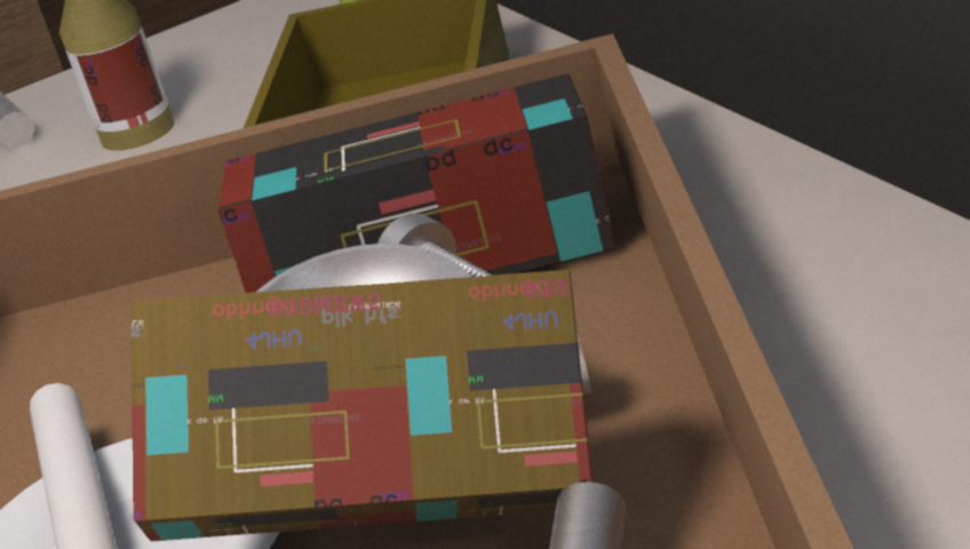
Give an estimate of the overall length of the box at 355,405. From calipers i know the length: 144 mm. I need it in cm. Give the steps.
Real size ≈ 14.4 cm (your figure)
Answer: 14.4 cm
